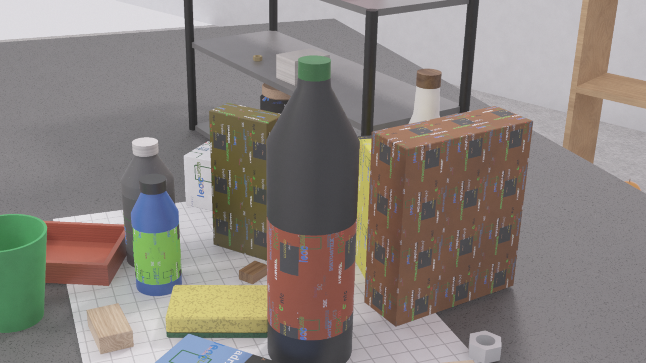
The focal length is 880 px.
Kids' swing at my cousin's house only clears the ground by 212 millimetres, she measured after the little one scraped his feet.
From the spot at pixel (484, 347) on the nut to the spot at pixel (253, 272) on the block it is 293 millimetres.
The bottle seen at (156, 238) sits 981 millimetres from the camera.
